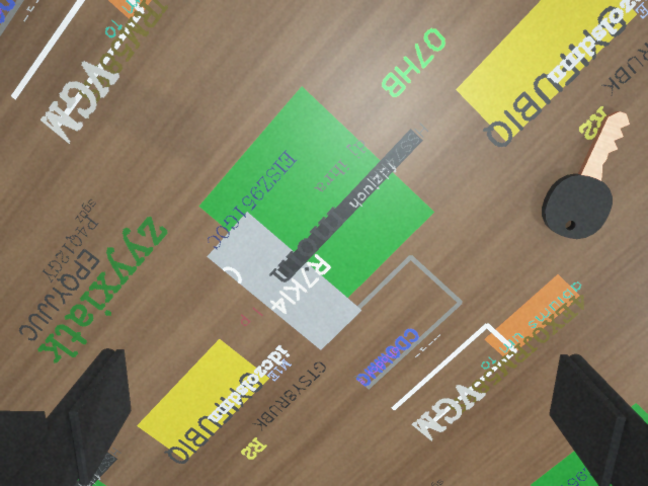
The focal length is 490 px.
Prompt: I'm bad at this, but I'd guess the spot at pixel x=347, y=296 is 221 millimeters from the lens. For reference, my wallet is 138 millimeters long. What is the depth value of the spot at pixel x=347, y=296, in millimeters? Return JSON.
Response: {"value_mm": 209}

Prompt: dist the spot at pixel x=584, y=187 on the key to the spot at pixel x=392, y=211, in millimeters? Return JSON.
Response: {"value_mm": 74}

